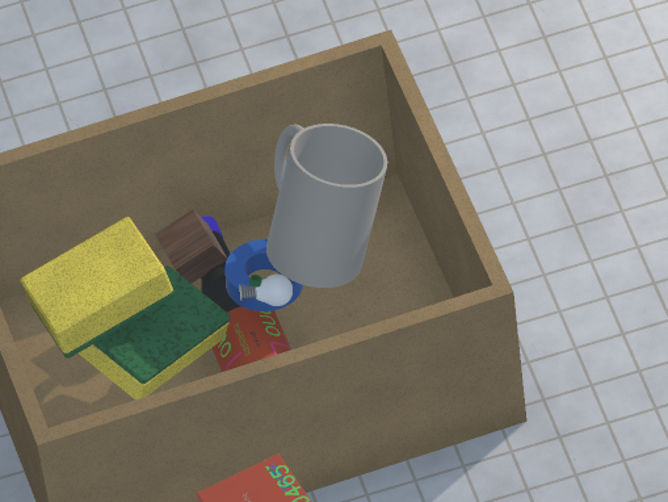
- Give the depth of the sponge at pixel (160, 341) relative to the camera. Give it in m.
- About 5.02 m from the camera.
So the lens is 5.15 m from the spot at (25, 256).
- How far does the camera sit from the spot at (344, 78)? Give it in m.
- That's 5.12 m.
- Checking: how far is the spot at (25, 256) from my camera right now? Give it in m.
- Depth: 5.15 m.
